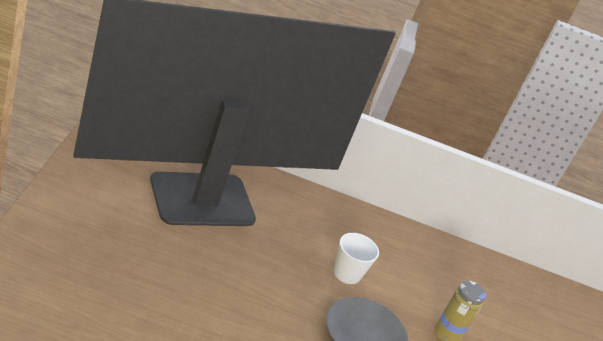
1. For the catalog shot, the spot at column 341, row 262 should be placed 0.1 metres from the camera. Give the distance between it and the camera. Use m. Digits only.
1.91
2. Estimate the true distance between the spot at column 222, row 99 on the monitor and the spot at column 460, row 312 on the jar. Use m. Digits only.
0.65
